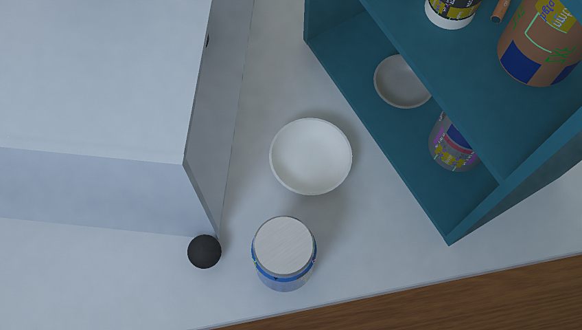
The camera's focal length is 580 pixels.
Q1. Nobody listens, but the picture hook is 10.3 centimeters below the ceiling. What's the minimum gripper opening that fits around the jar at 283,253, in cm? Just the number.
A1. 6.6

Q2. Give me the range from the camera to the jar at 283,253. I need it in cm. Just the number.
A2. 60

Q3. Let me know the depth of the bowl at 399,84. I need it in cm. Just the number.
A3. 76.3

